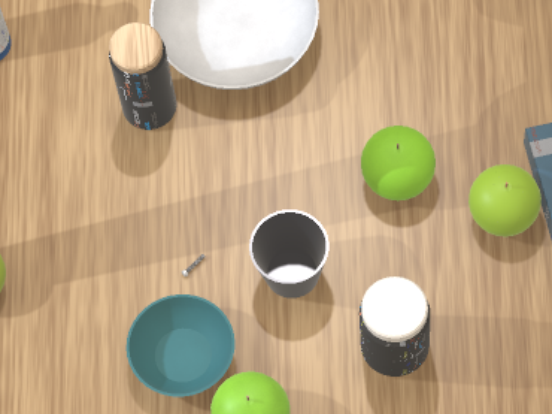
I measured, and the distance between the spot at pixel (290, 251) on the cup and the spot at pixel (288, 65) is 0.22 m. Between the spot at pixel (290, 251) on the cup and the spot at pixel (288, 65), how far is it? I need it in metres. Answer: That's given as 0.22 m.
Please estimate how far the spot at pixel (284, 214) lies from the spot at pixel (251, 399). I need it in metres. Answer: 0.21 m
